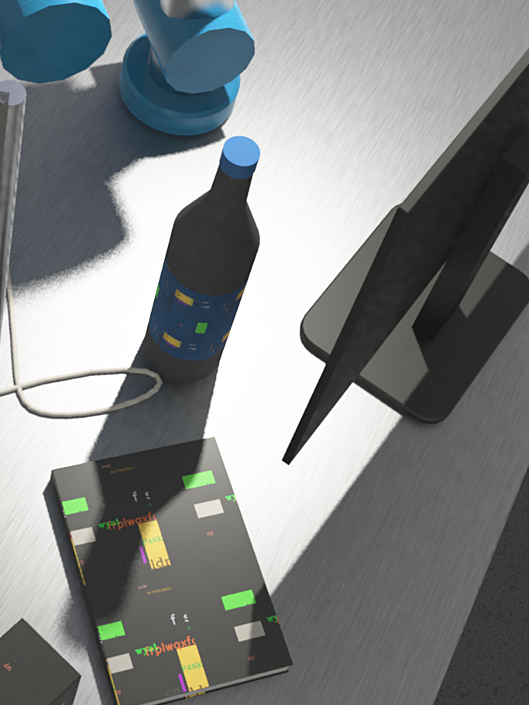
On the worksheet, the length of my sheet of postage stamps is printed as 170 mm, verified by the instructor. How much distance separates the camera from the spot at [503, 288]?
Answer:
Somewhere near 1548 mm.
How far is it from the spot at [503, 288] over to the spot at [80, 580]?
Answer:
I get 537 mm.
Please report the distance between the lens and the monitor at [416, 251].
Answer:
About 1145 mm from the camera.
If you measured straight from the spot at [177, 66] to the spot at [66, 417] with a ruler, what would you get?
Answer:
About 366 mm, straight-line.
